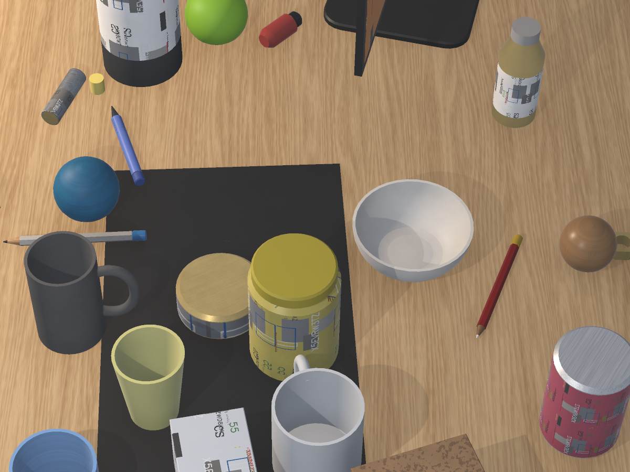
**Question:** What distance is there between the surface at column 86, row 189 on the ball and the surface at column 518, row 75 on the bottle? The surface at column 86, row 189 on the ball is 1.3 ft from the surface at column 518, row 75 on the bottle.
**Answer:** 1.3 ft

